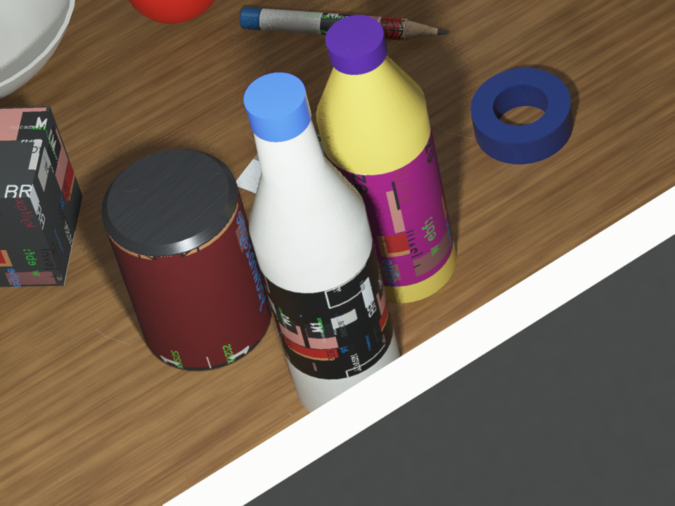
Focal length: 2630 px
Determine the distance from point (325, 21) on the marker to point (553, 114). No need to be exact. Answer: approx 17 centimeters
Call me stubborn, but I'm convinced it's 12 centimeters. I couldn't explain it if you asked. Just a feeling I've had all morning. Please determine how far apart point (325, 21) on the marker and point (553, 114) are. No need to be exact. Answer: Around 17 centimeters.
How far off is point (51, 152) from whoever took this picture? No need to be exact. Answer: Its depth is about 149 centimeters.
